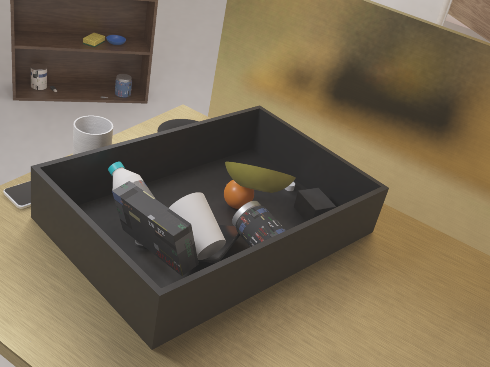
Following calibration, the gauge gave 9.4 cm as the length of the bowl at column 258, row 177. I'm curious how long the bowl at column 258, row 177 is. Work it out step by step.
Real span ≈ 9.4 cm (given)
No estimate is needed, so the answer is 9.4 cm.
